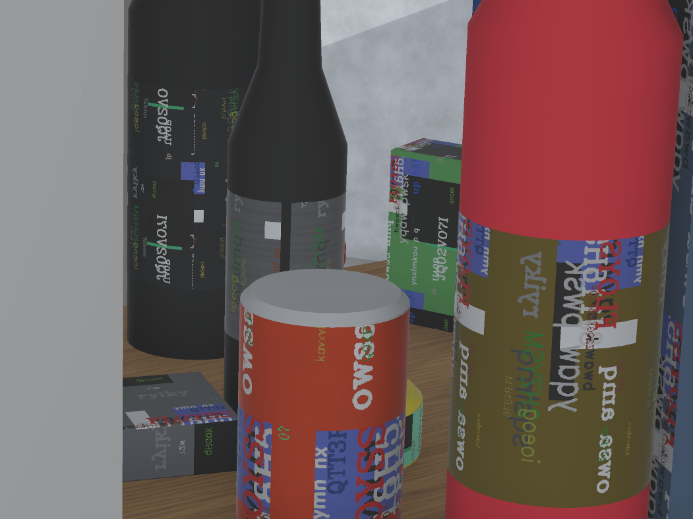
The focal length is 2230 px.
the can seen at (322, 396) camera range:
94.2cm.
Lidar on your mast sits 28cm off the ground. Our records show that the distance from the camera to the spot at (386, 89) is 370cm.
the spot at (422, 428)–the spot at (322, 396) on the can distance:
18.8cm.
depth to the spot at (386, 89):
370cm.
